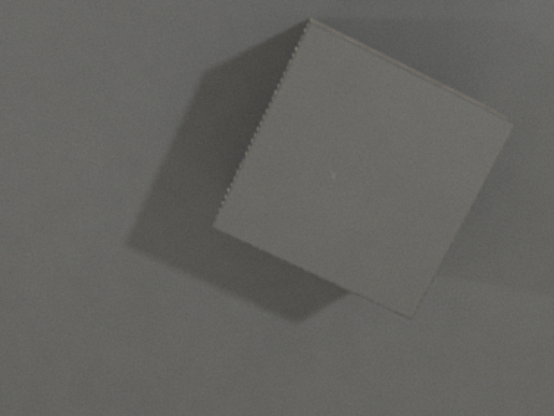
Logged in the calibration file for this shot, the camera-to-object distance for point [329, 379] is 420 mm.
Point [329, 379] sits 420 mm from the camera.
